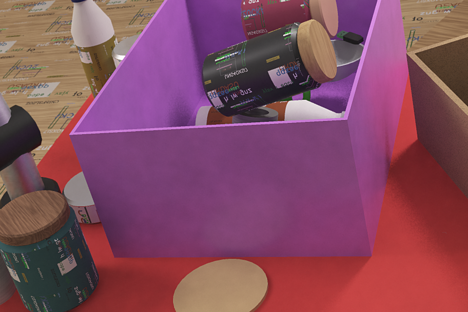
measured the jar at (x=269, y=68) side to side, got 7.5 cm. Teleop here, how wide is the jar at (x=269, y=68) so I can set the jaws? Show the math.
True span = 7.5 cm, as given
So the width is 7.5 cm.
